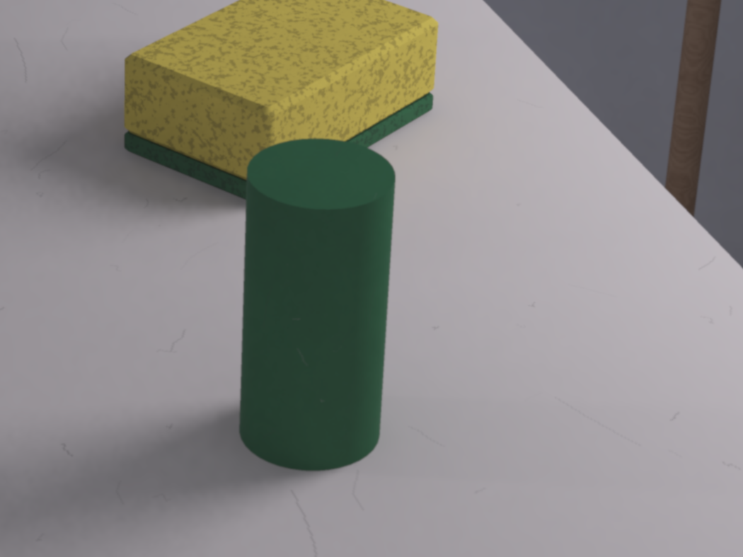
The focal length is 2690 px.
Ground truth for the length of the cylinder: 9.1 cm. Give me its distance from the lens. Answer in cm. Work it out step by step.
Actual size = 9.1 cm (given)
Opposite edges: (303, 470), (323, 139)
Apparent size = √((323 - 303)² + (470 - 139)²) = 332 px
Depth = focal length × actual size / apparent size = 2690 × 9.1 / 332 = 73.7 cm
